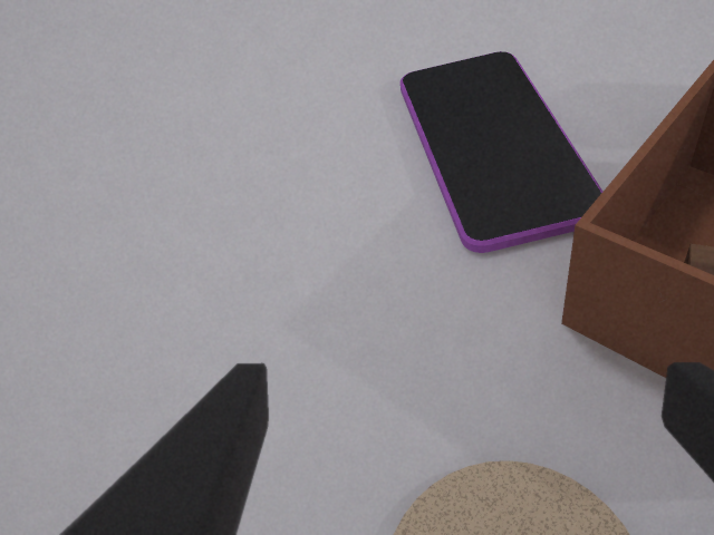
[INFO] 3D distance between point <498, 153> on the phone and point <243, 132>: 15.6 centimetres
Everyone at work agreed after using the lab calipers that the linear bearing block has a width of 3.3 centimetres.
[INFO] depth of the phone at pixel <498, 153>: 34.3 centimetres
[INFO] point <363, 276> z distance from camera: 31.4 centimetres
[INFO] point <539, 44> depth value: 41.6 centimetres
